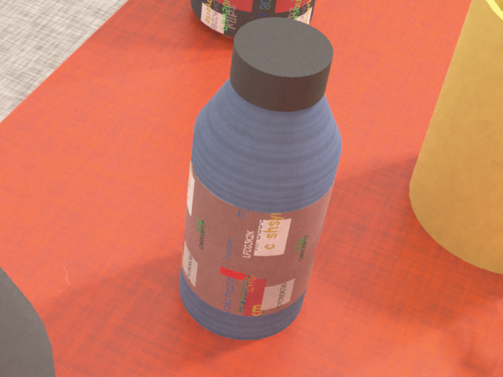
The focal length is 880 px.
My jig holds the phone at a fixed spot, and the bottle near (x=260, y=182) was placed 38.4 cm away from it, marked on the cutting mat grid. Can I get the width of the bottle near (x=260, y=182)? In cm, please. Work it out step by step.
Depth = 38.4 cm (your figure)
Edge pixels: (189, 171), (333, 186)
Size in the image = √((333 - 189)² + (186 - 171)²) = 145 px
Actual size = depth × size in the image / focal length = 38.4 × 145 / 880 = 6.3 cm
